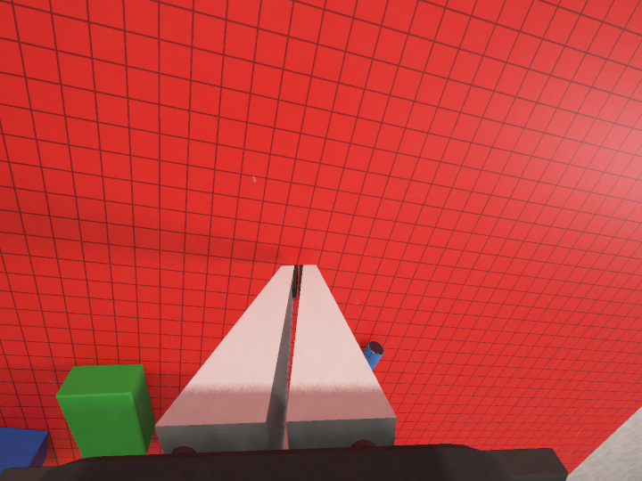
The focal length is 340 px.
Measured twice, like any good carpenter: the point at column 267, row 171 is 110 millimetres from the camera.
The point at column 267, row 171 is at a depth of 110 millimetres.
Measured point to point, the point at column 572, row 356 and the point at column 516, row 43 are 168 millimetres apart.
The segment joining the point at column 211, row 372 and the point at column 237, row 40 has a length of 84 millimetres.
